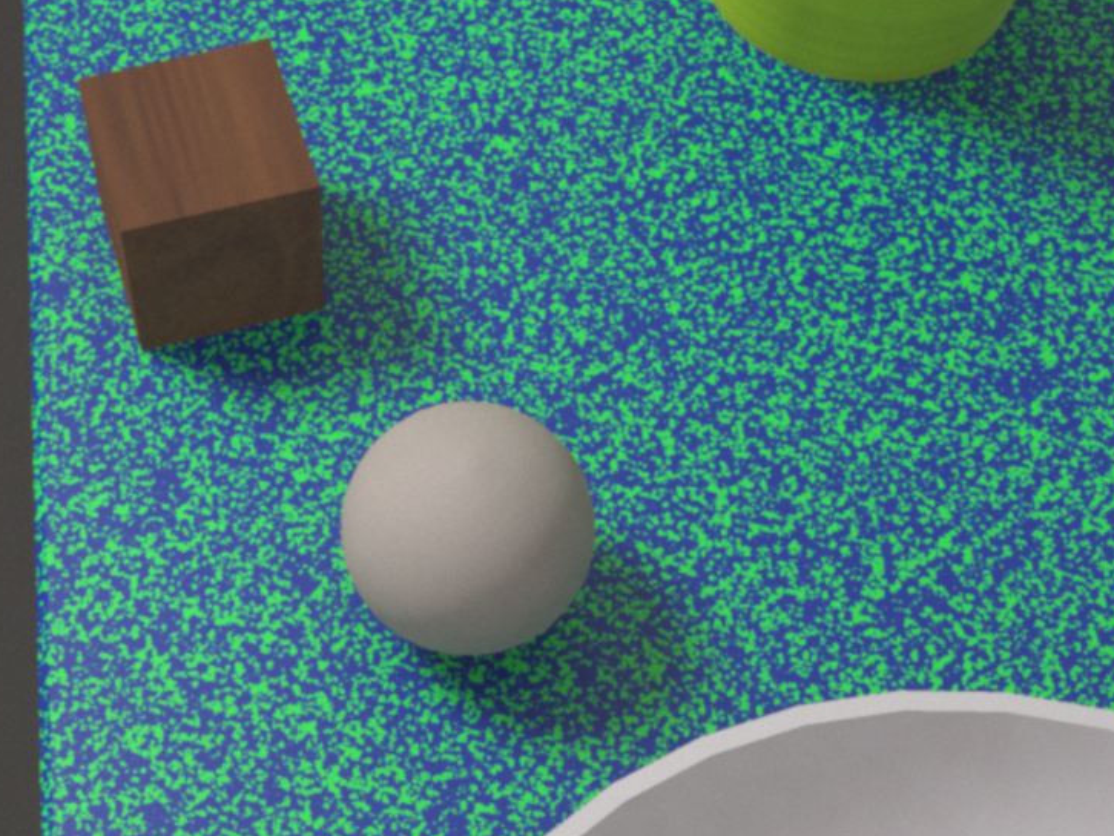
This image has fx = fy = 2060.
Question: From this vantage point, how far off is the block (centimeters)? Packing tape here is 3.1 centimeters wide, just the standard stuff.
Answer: Around 33.7 cm.

